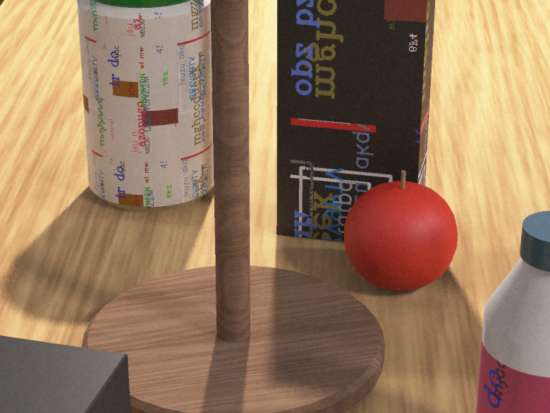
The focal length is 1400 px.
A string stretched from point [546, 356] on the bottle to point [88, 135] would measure 40 centimeters.
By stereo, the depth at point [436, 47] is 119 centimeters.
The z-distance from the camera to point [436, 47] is 119 centimeters.
